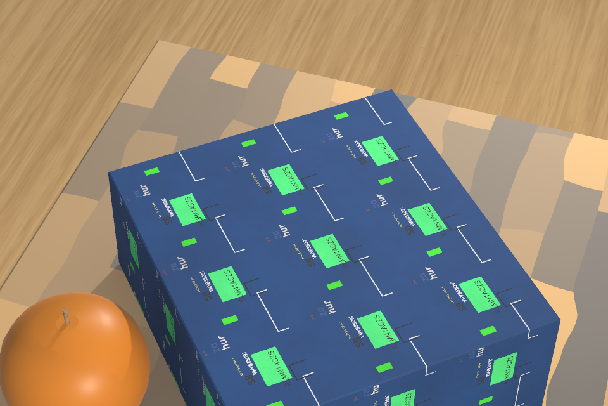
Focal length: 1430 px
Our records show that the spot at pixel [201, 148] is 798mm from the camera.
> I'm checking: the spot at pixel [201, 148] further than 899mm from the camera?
No
